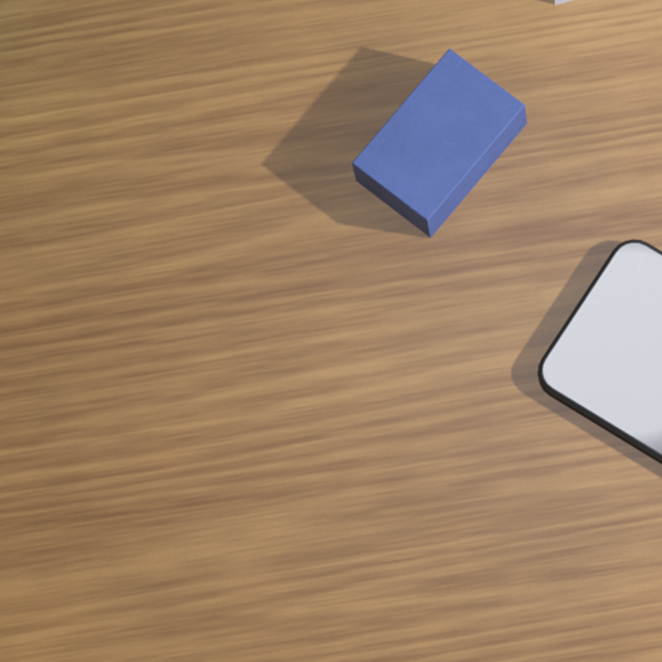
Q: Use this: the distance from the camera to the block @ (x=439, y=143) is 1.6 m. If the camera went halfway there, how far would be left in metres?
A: It works out to 0.8 m.
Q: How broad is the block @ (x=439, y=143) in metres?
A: 0.04 m wide.
